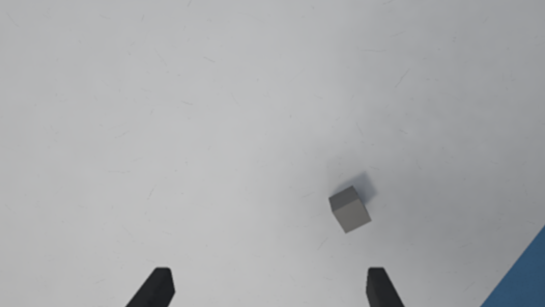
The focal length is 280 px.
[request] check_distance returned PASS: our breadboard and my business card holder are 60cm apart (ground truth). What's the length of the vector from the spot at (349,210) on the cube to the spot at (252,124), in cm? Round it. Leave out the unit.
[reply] 13
